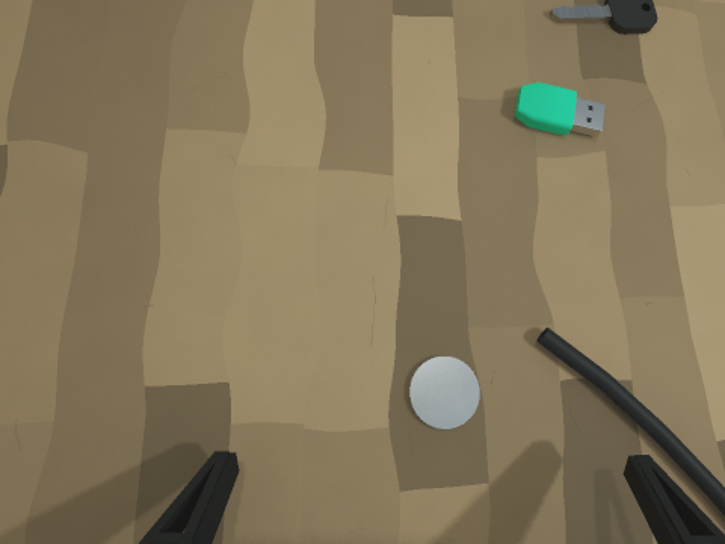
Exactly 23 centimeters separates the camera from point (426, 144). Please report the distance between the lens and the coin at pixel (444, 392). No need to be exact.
20 centimeters

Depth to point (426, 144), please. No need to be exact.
23 centimeters

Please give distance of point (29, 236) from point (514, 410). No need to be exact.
21 centimeters

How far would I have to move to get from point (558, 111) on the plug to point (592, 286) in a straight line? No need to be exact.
8 centimeters

